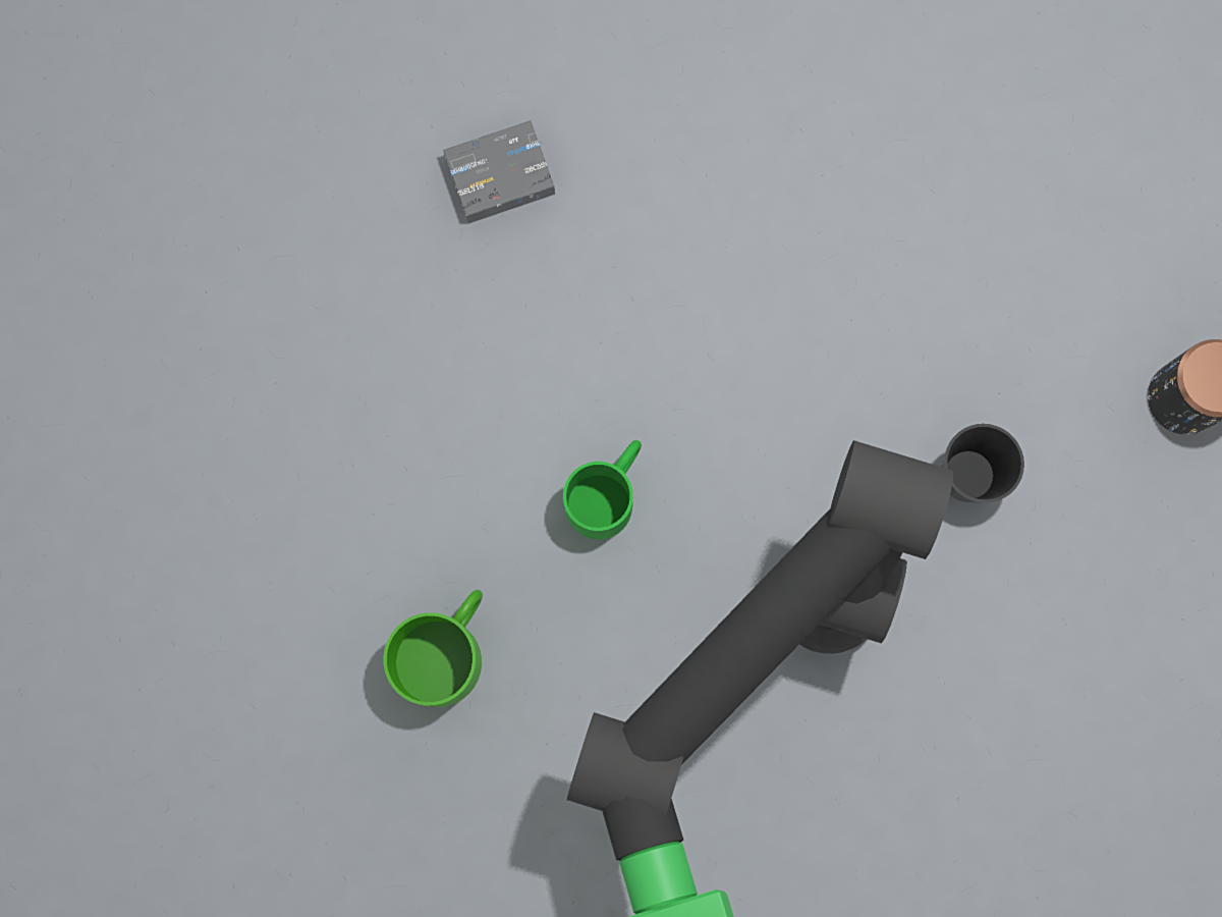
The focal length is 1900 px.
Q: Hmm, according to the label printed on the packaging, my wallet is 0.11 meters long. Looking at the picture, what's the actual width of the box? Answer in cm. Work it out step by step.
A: Distance from the camera ~ 188.7 cm
Edges: (455, 187), (543, 157)
Span in pixels = sqrt((543 - 455)**2 + (187 - 157)**2) = 93 px
True span = distance from the camera * span in pixels / focal length = 188.7 * 93 / 1900 = 9.2 cm
